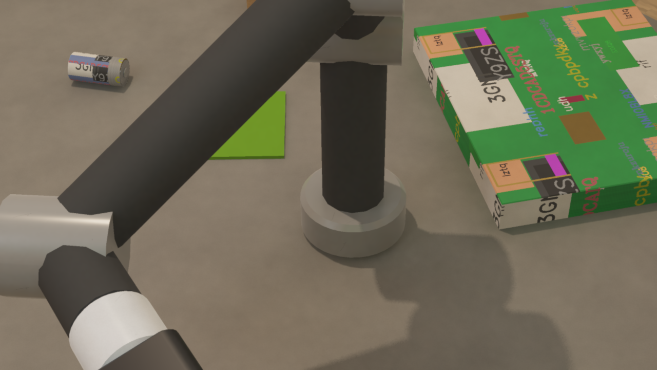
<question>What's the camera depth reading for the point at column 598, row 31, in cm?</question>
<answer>110.1</answer>
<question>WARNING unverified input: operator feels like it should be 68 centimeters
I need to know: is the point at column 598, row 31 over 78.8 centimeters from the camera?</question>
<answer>Yep.</answer>
